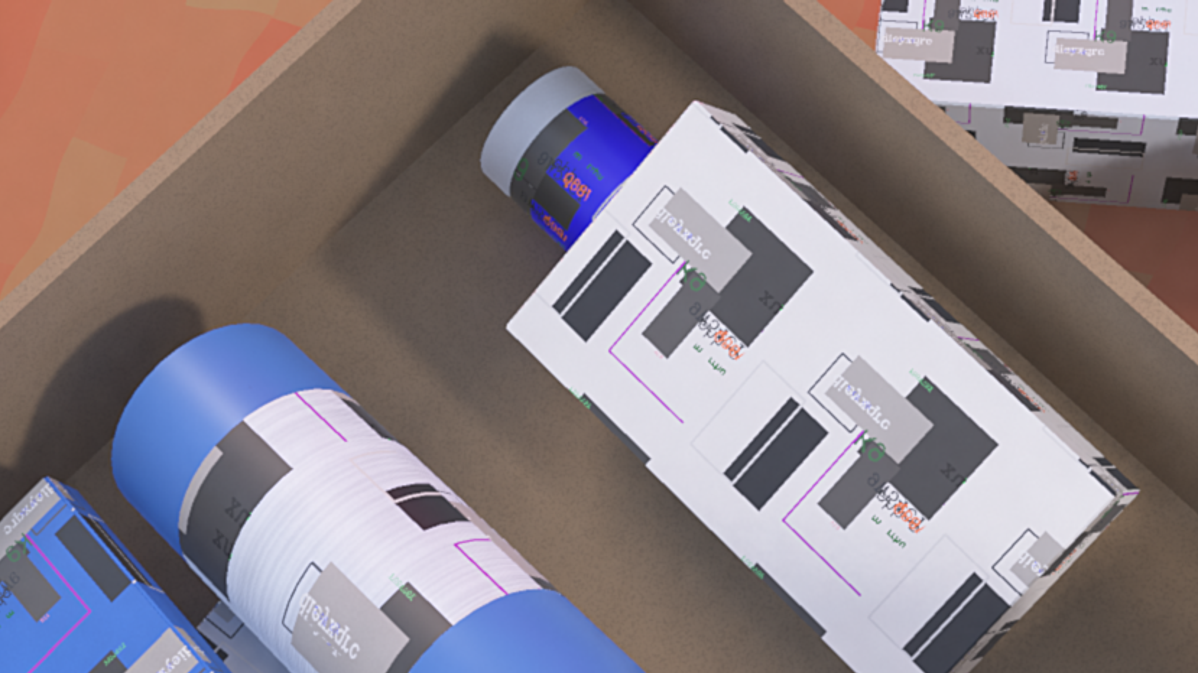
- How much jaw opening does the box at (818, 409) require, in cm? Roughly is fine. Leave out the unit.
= 10
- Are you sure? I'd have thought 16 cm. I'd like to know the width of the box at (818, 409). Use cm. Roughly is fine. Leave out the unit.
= 10
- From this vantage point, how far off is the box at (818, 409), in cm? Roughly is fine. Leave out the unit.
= 84
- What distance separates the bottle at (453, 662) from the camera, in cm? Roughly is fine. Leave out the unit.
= 78
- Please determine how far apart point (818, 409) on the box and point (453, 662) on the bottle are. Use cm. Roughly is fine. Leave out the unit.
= 15
